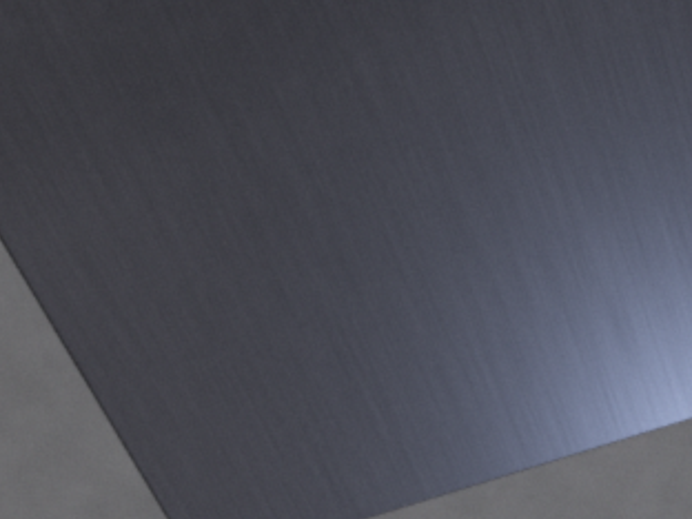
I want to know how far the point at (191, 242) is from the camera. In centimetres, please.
about 41.4 cm

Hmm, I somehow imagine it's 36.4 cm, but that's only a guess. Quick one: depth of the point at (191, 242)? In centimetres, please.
about 41.4 cm

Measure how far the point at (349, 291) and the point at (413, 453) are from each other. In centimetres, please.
about 7.1 cm

